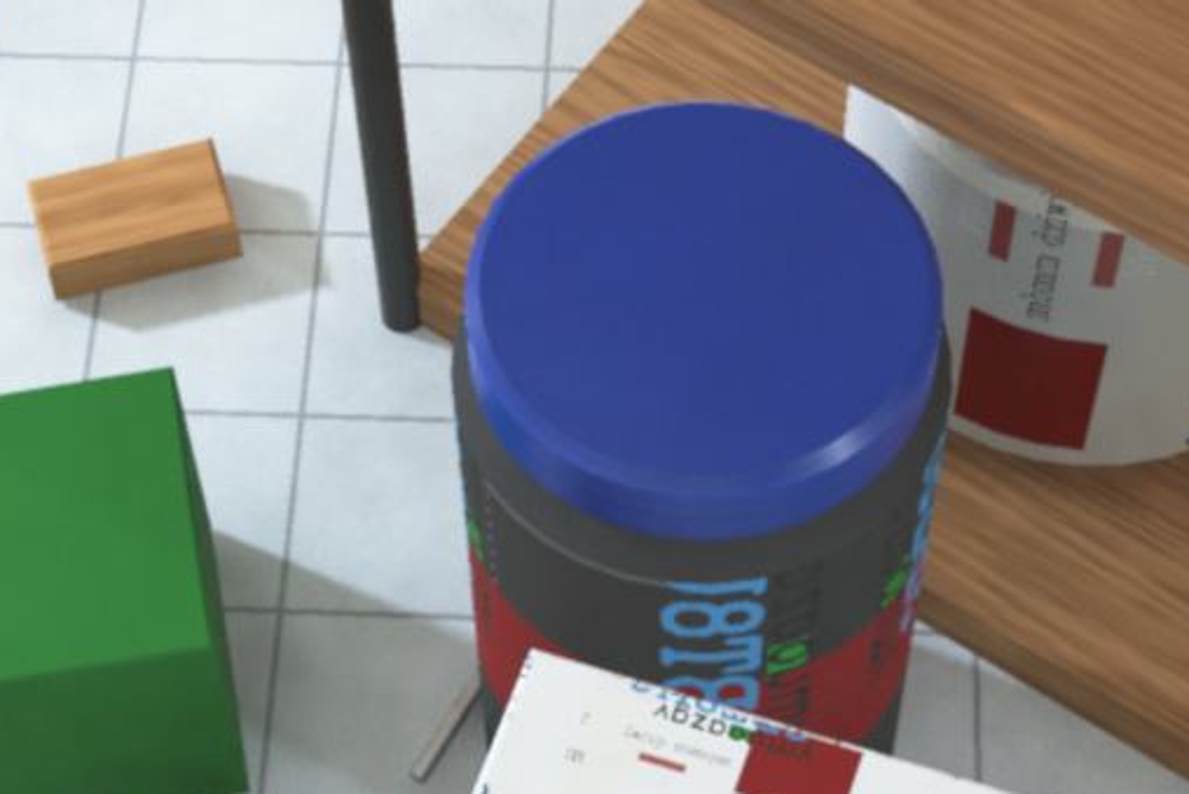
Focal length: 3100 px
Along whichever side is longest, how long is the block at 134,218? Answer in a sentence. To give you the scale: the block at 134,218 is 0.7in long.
The span of the block at 134,218 along its longest direction is 0.7in.
